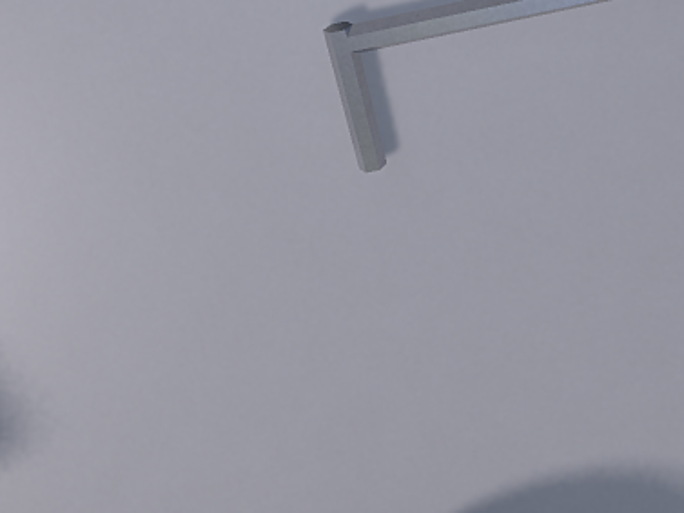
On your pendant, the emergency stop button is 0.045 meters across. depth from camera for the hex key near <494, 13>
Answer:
0.185 meters
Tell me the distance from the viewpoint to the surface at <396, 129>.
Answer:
0.202 meters
